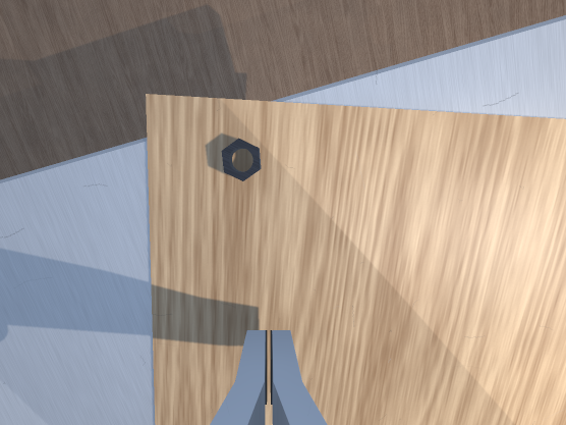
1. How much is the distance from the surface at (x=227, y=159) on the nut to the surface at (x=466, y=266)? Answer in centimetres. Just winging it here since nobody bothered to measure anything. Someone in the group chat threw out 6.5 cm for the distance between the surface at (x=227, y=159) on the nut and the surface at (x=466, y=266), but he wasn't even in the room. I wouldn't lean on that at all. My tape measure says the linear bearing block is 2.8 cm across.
Around 12.7 centimeters.
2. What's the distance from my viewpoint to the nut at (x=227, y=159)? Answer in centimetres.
Around 11.6 centimeters.
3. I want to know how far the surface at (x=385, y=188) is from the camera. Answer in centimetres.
Around 13 centimeters.
